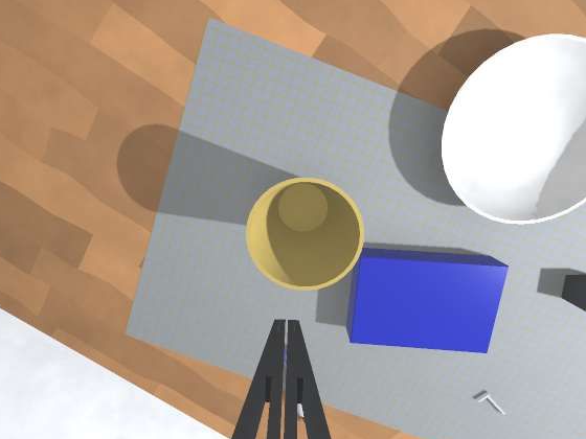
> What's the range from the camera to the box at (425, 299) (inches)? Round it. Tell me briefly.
It's 11 inches away.
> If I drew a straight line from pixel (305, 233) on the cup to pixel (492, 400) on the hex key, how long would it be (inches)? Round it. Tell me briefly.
Straight line: 12 inches.
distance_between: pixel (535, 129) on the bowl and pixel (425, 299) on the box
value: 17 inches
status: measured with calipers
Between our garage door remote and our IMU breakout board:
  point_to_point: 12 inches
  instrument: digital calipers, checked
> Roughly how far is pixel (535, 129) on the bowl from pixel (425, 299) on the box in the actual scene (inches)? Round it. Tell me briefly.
I get 17 inches.
